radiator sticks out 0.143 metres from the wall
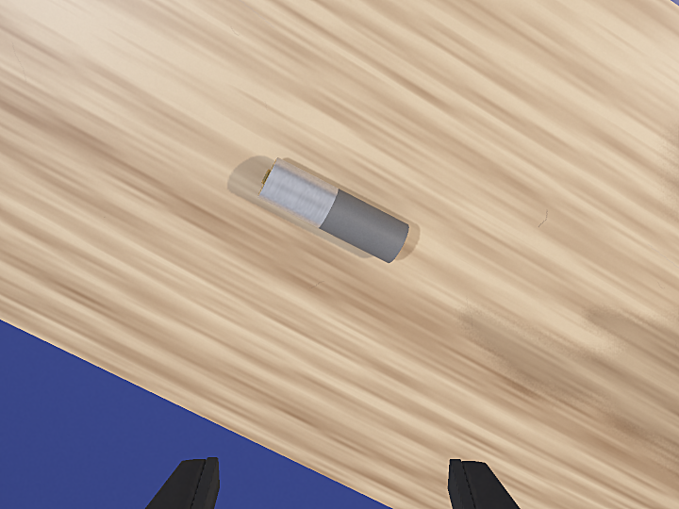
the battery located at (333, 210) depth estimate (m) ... 0.308
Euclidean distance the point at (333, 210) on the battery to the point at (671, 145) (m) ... 0.166
